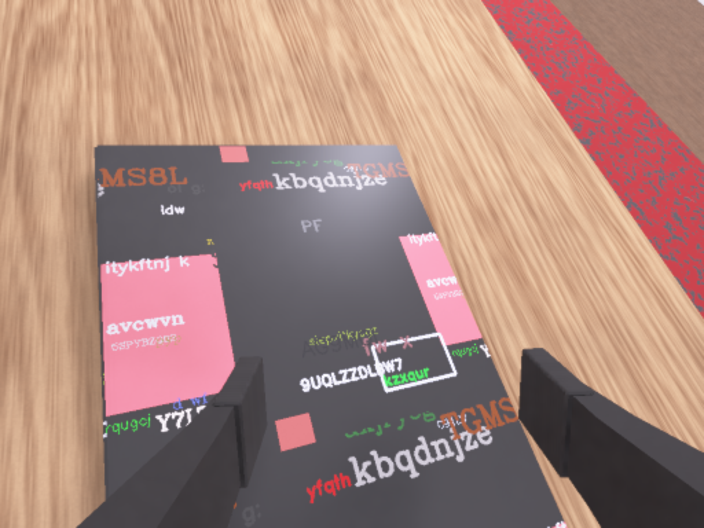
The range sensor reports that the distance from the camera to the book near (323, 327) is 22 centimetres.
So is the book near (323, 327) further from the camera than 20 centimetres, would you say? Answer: Yep.
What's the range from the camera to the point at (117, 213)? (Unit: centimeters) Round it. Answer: 22 centimetres.
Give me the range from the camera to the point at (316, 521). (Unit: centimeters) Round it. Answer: 18 centimetres.
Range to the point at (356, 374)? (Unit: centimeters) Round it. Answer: 21 centimetres.
